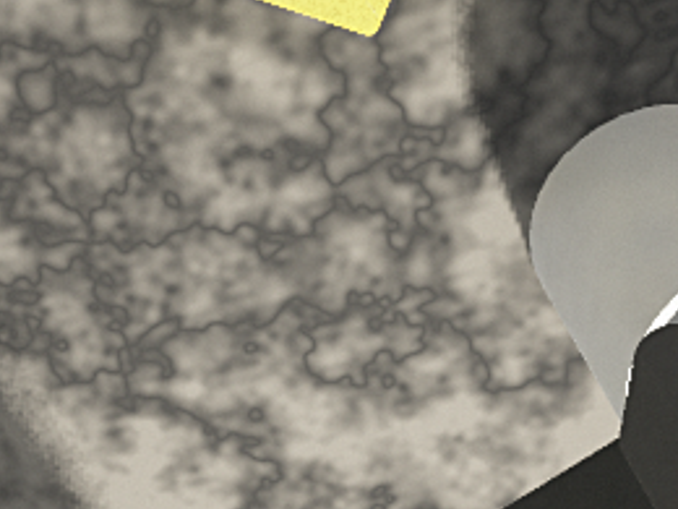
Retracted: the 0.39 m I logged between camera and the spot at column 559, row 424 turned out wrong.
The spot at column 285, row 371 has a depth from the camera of 0.409 m.
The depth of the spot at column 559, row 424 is 0.432 m.
